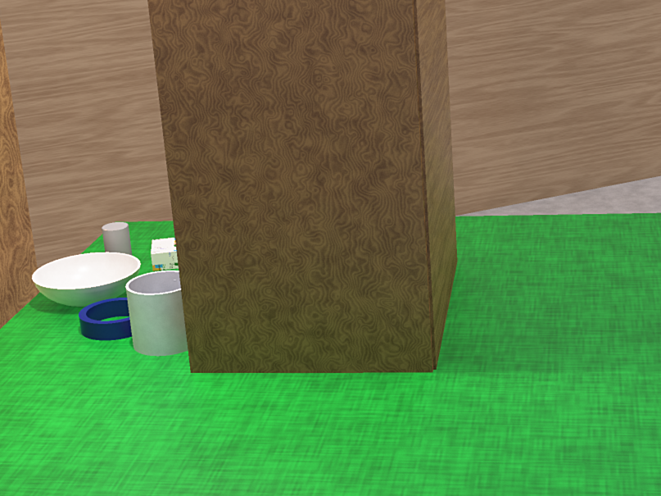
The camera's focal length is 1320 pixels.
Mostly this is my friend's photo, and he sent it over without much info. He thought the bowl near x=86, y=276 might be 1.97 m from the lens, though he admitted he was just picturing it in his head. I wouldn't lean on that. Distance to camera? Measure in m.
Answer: It's roughly 1.95 metres from the lens.
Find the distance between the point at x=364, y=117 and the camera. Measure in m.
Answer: The depth is 1.48 metres.
